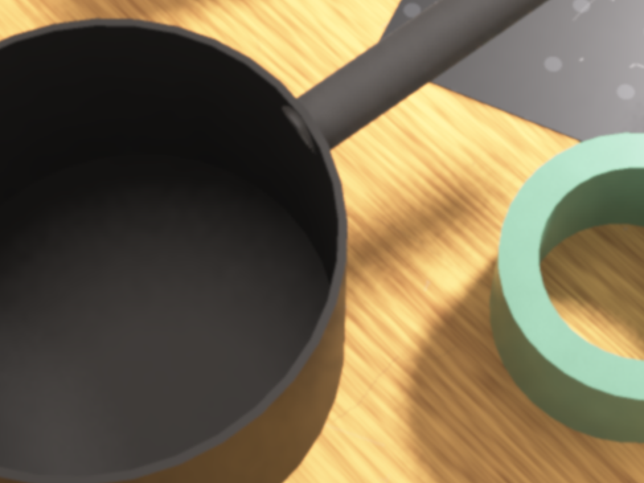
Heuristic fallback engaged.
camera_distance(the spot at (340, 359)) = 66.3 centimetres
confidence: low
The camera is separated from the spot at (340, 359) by 56.2 centimetres.
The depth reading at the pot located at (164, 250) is 60.4 centimetres.
